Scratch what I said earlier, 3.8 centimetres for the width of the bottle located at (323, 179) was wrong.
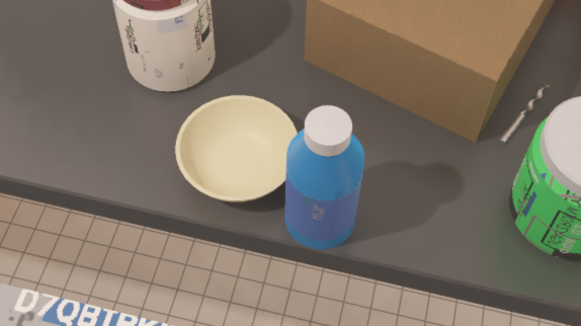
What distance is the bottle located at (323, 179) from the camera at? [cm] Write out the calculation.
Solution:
Actual size ≈ 5.0 cm
Endpoints: (285, 177), (361, 177)
Apparent size = 361 - 285 = 76 px
Focal length ≈ 860 px
Depth = focal length * actual size / apparent size = 860 * 5.0 / 76 = 56.6 cm
